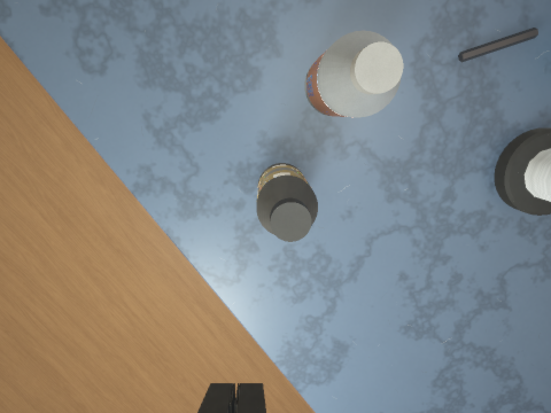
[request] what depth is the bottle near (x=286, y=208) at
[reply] Approx. 0.256 metres
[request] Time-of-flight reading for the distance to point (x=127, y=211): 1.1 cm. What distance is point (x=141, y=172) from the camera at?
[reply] Approx. 0.374 metres
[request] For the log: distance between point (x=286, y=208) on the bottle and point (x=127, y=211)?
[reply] Approx. 0.921 metres
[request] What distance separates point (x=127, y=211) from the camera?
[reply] About 1.061 metres, going by the photo. Is 1.1 cm a typo?
